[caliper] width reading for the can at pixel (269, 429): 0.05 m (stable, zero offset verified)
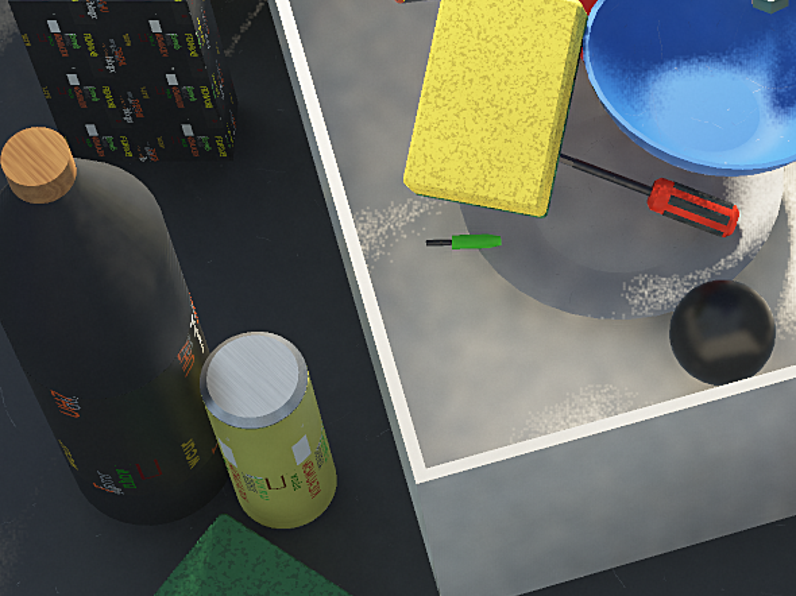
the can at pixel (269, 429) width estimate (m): 0.05
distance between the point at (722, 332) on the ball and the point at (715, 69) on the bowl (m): 0.14
